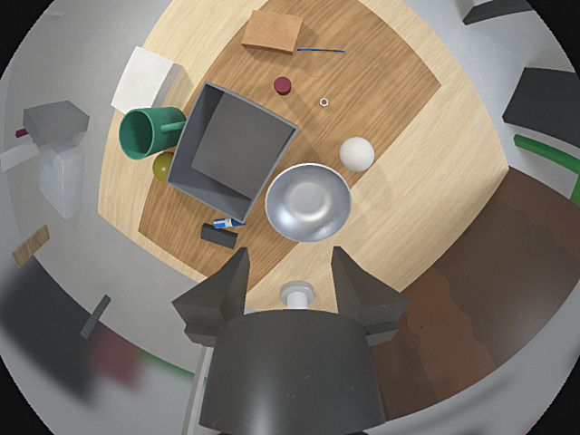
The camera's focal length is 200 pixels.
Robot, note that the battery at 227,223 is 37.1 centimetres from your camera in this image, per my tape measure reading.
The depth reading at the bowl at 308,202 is 36.5 centimetres.
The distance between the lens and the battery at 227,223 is 37.1 centimetres.
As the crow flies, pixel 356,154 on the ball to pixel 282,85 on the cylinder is 14.6 centimetres.
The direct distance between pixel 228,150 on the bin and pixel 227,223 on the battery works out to 13.7 centimetres.
